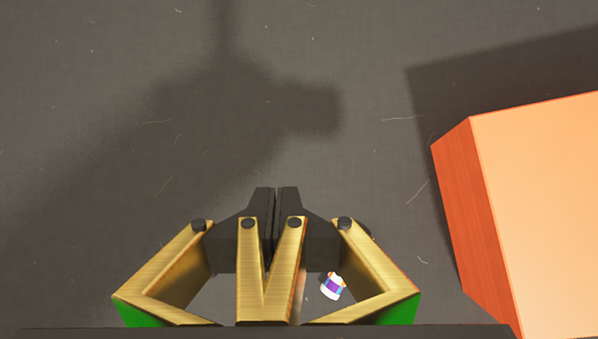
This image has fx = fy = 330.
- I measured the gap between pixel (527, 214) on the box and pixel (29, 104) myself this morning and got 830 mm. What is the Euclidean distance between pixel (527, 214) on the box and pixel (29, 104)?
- 830 mm.
